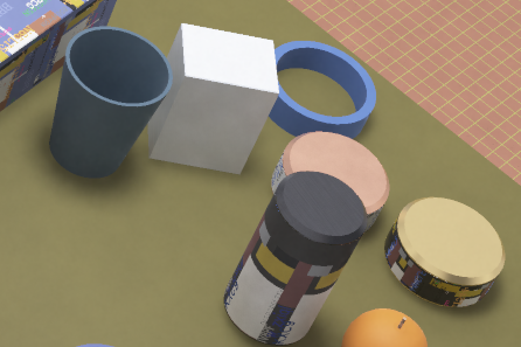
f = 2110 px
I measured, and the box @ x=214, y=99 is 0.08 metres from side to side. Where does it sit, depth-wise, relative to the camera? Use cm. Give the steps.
Physical size = 8.0 cm (from the question)
Endpoints: (169, 91), (270, 110)
Apparent size = sqrt((270 - 169)^2 + (110 - 91)^2) = 103 px
Depth = focal length * physical size / apparent size = 2110 * 8.0 / 103 = 163.9 cm
